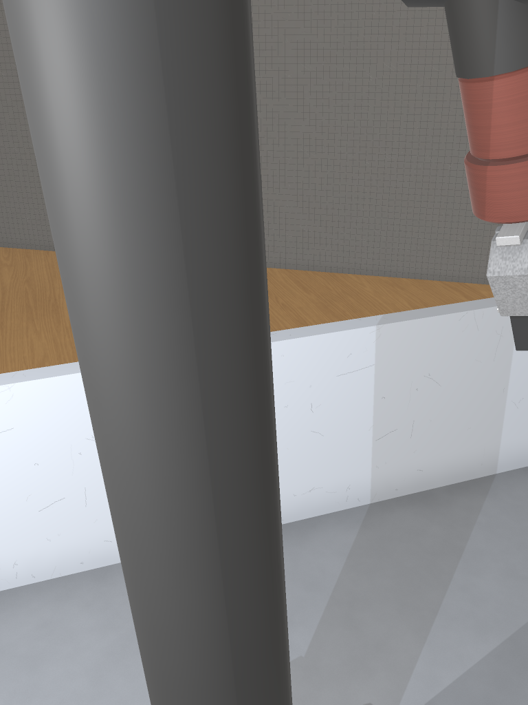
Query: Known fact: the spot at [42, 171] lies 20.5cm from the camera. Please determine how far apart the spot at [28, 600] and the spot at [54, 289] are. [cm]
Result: 335.2 cm
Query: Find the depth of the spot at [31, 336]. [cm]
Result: 332 cm
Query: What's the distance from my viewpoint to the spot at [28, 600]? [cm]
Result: 70.3 cm
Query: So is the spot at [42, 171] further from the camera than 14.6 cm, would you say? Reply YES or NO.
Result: YES
